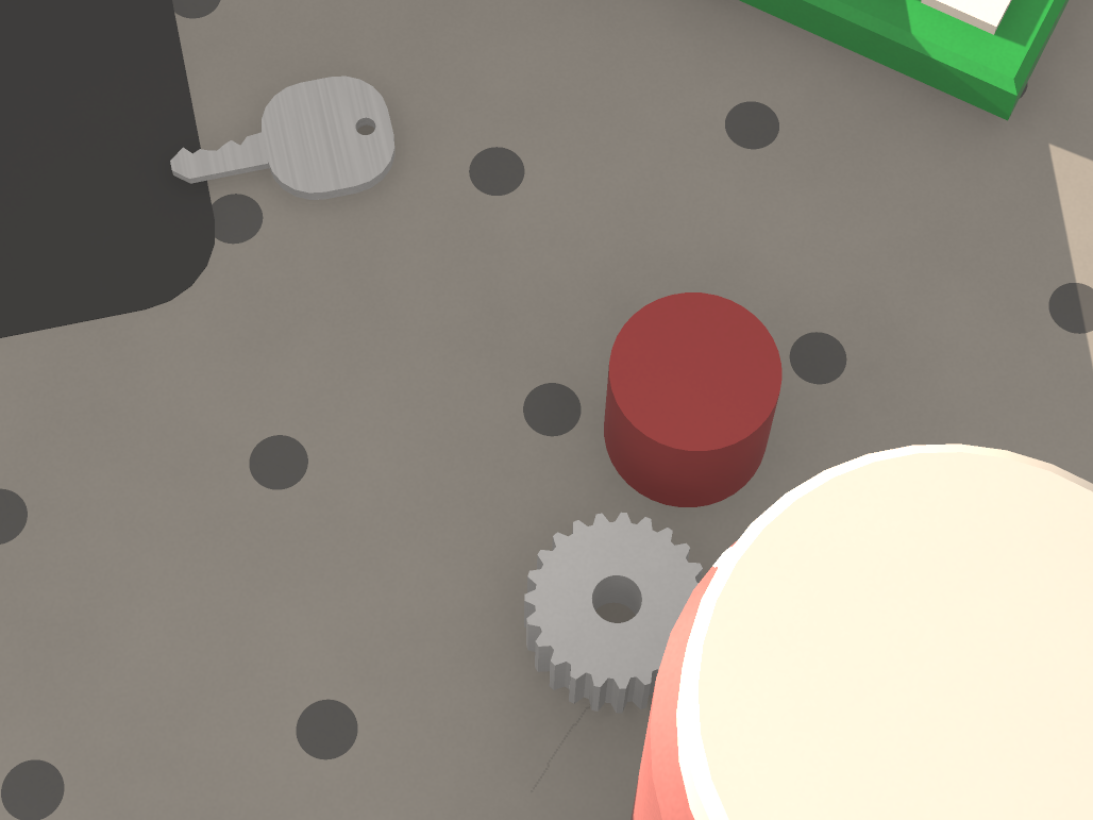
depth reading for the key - 48.1 cm
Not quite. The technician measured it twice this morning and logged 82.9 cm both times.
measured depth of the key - 82.9 cm
